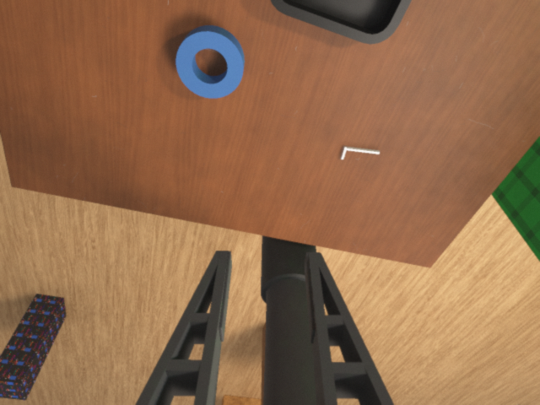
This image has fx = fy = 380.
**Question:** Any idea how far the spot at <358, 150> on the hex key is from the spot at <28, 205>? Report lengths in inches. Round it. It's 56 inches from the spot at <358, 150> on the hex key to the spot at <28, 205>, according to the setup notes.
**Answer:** 56

